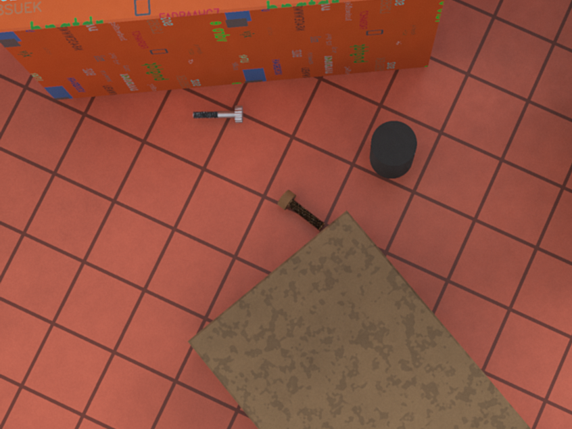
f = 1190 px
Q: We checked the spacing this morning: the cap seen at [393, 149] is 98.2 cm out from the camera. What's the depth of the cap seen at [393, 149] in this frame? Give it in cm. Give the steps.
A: Depth = 98.2 cm (as stated)
Answer: 98.2 cm
